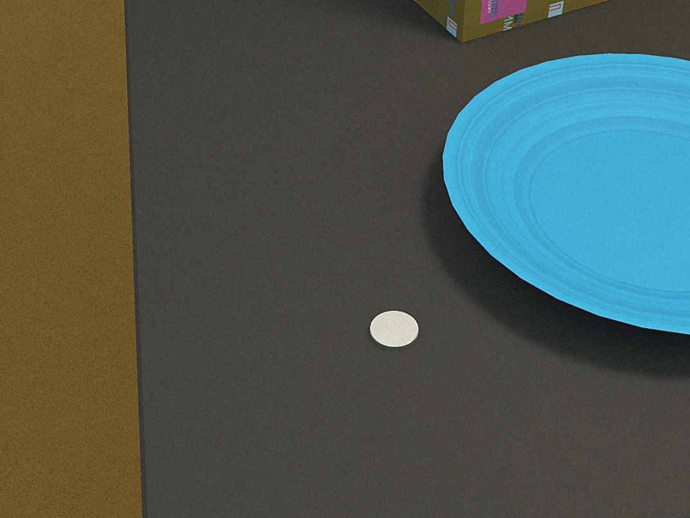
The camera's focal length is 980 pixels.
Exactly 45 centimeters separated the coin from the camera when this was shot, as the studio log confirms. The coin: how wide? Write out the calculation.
Depth = 45.0 cm (given)
Opposite edges: (370, 330), (418, 330)
Size in the image = 418 - 370 = 48 px
True size = depth · size in the image / focal length = 45.0 · 48 / 980 = 2.2 cm
